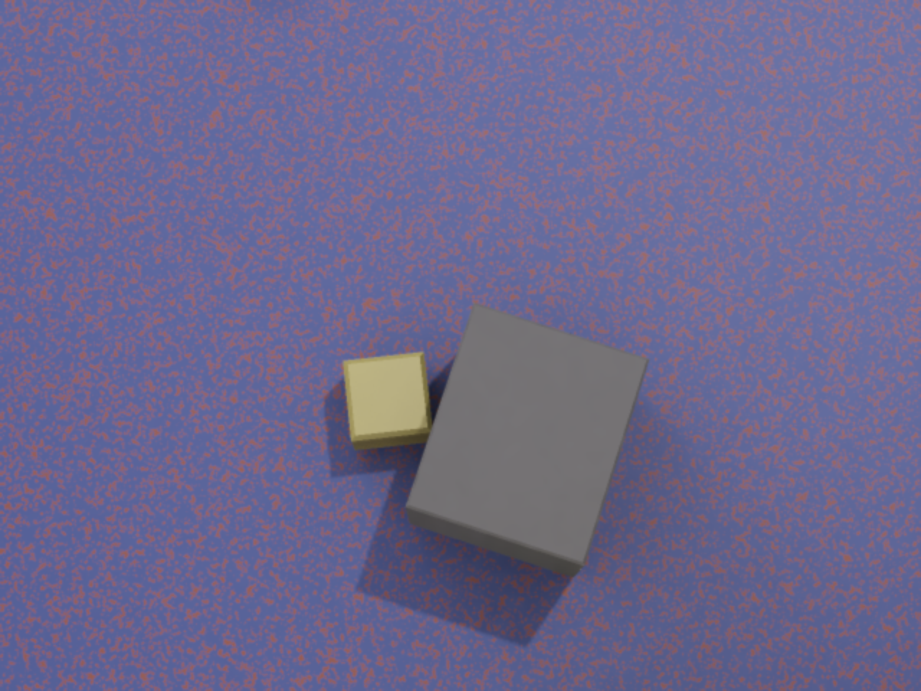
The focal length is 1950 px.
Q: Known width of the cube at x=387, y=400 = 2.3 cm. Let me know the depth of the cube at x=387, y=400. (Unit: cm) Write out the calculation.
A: Real size = 2.3 cm (given)
Edge pixels: (347, 405), (427, 396)
Size in pixels = sqrt((427 - 347)**2 + (405 - 396)**2) = 81 px
Distance = focal length * real size / size in pixels = 1950 * 2.3 / 81 = 55.4 cm
